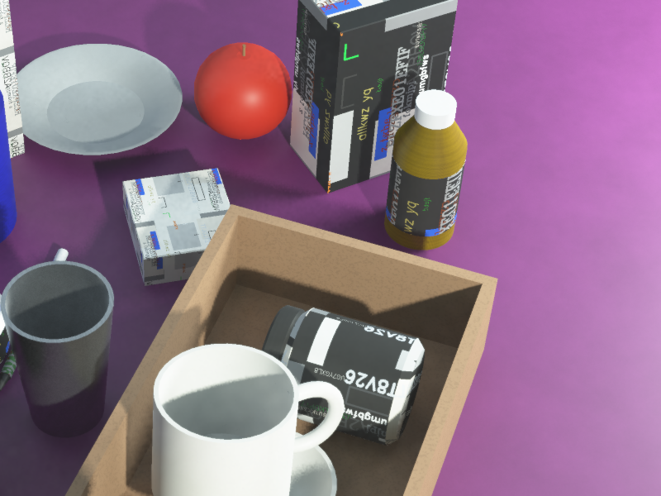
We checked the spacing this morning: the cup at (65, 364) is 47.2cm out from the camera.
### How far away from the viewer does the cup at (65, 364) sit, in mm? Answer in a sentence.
The answer is 472 millimeters.

